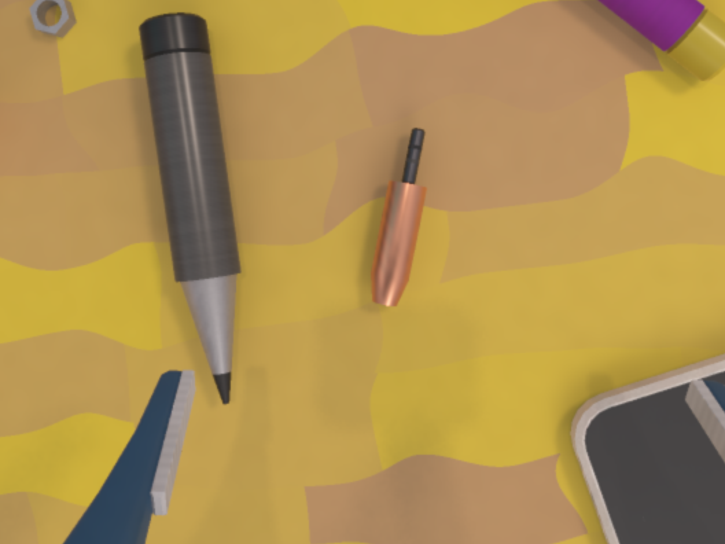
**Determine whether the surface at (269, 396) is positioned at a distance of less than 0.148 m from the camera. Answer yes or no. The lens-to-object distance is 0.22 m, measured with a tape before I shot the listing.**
No

